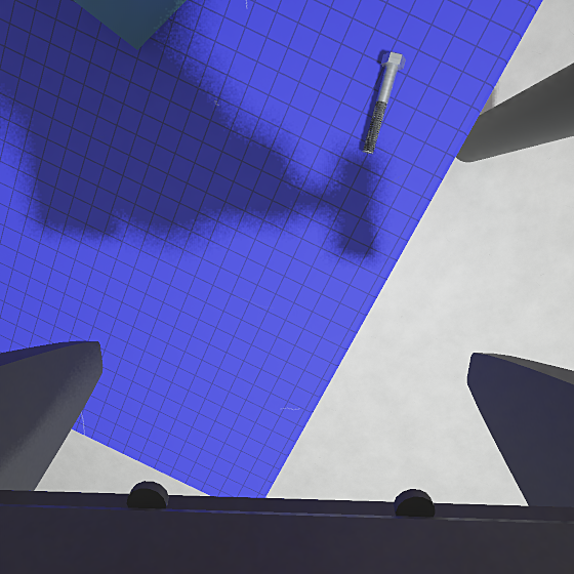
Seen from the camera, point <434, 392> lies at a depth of 101.9 centimeters.
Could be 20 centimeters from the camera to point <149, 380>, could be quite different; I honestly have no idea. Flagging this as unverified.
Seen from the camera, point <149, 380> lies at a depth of 19.6 centimeters.
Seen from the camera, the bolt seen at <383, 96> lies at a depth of 14.7 centimeters.
